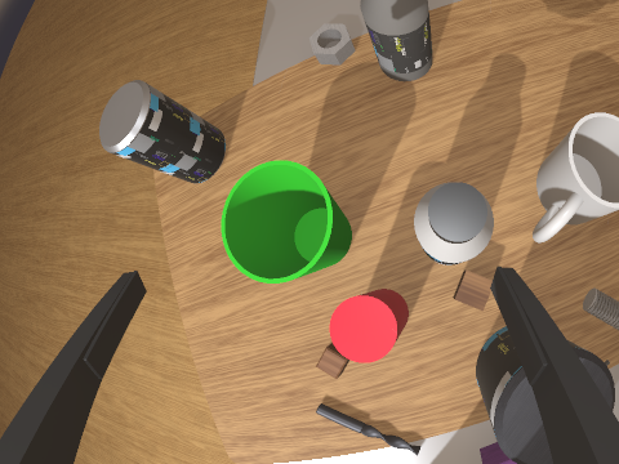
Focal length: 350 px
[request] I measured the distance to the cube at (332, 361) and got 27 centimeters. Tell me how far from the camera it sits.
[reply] 27 centimeters
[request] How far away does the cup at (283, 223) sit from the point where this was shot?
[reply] 29.3 centimeters
